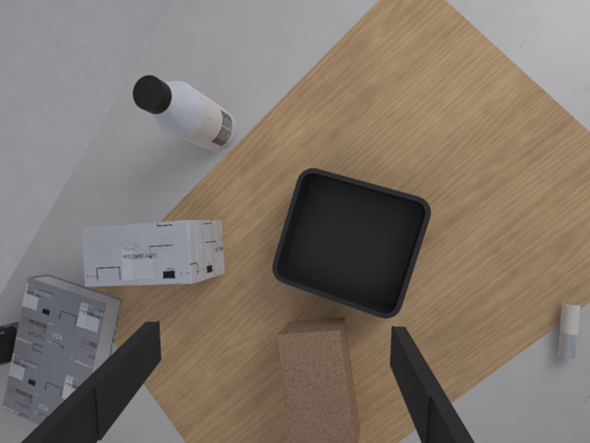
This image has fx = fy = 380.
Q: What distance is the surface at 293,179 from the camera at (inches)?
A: 17 inches
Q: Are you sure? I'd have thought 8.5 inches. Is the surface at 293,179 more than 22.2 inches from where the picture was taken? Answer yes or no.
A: no
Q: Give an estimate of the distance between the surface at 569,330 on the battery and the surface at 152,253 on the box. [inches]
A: 16.2 inches
